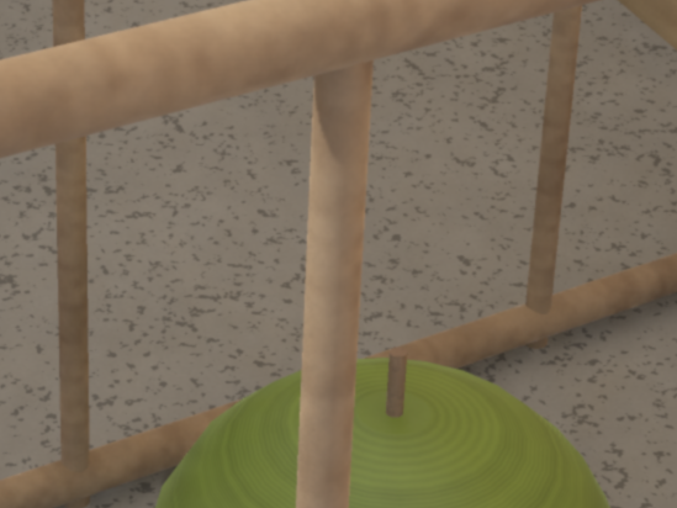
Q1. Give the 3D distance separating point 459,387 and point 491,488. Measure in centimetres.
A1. 2.2

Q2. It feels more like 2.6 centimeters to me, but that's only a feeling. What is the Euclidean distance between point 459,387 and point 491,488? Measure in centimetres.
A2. 2.2

